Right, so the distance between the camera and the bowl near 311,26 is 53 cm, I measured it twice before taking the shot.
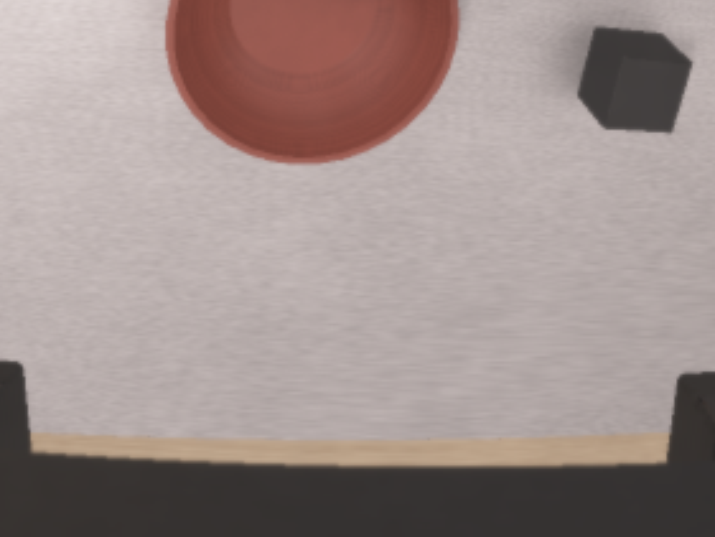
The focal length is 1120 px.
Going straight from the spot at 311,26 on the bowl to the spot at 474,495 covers 45.4 cm.
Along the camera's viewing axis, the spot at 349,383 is 67 cm out.
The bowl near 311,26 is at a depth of 53 cm.
